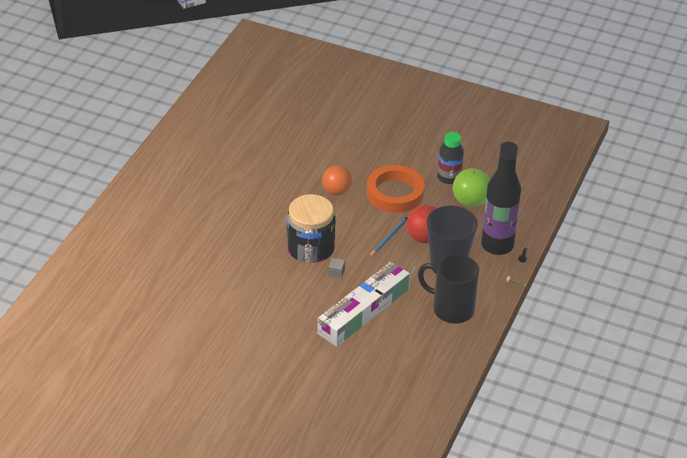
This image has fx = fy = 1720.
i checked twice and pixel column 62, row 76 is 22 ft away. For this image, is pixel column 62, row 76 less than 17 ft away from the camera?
no

